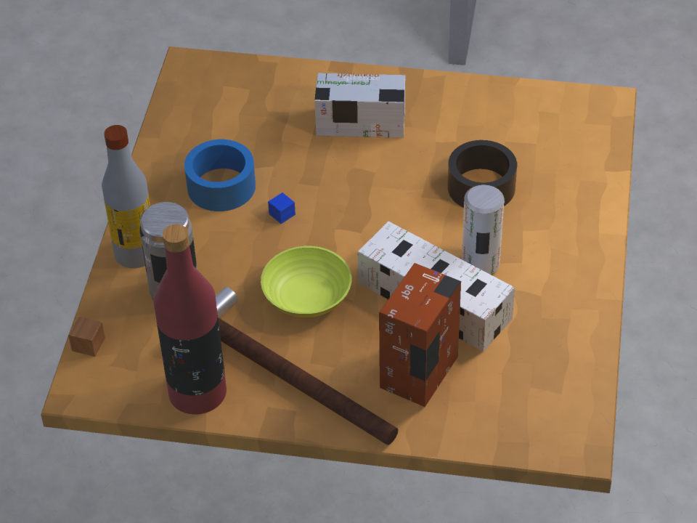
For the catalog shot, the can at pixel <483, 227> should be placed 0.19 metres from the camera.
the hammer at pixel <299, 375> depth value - 2.19 metres
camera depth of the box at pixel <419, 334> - 2.08 metres
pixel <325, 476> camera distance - 3.23 metres
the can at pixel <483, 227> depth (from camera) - 2.25 metres
